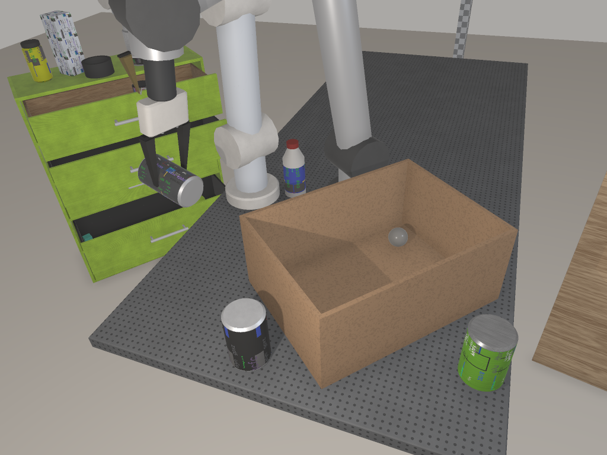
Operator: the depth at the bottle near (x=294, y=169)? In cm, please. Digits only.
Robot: 119.1
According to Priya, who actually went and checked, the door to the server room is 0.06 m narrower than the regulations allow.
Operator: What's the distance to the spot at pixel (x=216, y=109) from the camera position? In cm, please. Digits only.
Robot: 176
